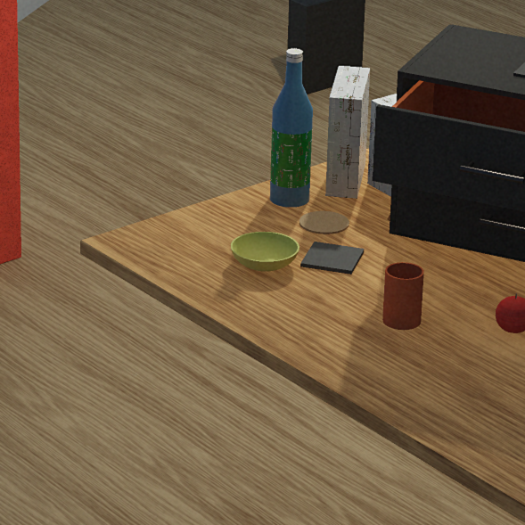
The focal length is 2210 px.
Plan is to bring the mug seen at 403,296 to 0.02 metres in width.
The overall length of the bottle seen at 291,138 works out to 0.31 metres.
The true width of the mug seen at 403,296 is 0.06 metres.
